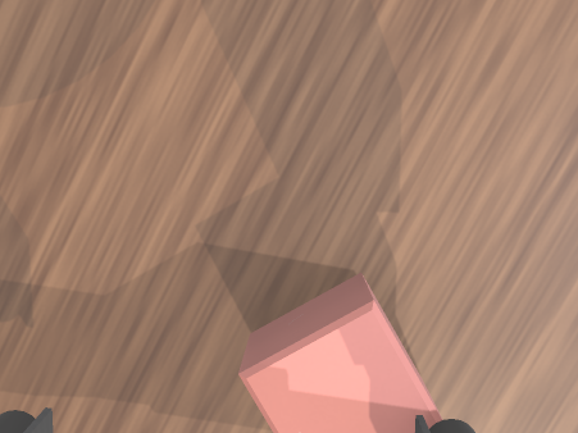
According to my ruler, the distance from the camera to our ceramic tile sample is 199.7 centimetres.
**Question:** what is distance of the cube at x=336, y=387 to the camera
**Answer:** ~11.4 centimetres

